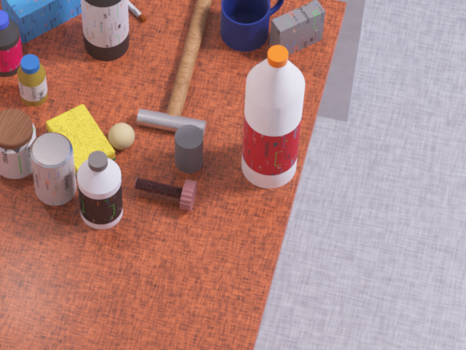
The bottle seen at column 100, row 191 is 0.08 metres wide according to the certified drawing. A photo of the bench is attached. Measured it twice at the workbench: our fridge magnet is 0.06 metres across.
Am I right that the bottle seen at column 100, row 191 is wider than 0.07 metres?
Yes.

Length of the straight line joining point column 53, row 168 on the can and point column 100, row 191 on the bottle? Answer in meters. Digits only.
0.1

